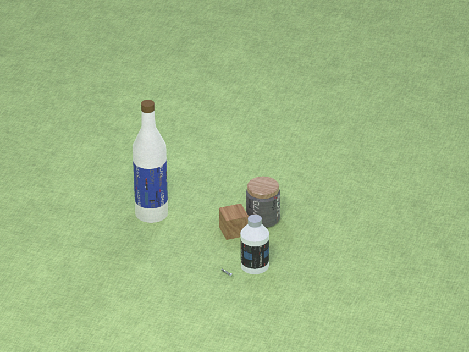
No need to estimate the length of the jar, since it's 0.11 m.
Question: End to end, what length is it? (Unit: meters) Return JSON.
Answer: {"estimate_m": 0.11}

